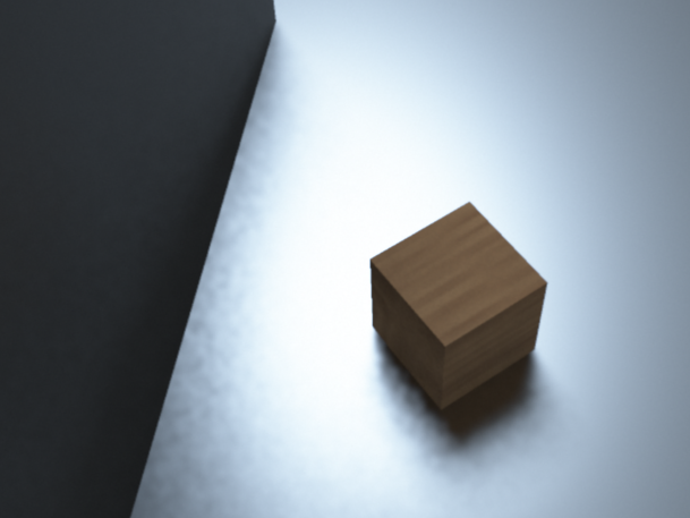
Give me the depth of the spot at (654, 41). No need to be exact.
13 inches.

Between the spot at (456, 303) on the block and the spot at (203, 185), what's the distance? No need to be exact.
3 inches.

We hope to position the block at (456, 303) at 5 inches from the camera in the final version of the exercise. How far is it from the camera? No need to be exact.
9 inches.

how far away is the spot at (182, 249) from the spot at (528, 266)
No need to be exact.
3 inches.

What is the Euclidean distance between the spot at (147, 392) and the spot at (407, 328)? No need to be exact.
2 inches.

